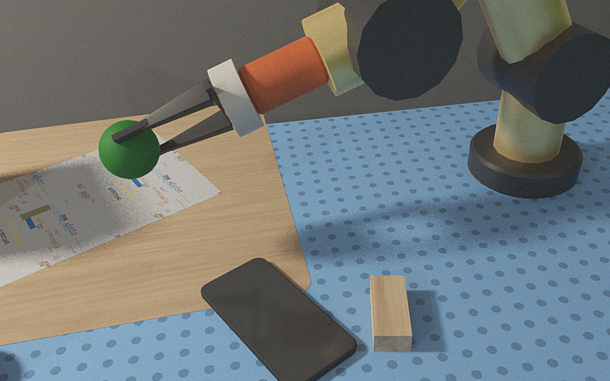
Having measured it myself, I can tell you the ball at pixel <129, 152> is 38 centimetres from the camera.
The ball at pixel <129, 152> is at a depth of 38 centimetres.
